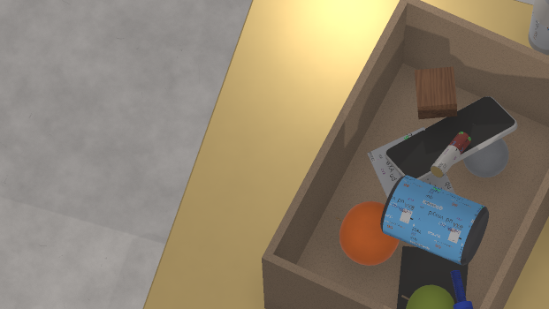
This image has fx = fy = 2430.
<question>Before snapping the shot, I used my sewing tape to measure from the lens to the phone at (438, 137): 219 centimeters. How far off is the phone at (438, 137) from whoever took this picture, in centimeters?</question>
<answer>219</answer>
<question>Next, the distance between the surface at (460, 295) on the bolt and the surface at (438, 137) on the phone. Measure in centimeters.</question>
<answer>15</answer>
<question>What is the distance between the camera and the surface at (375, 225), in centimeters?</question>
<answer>217</answer>
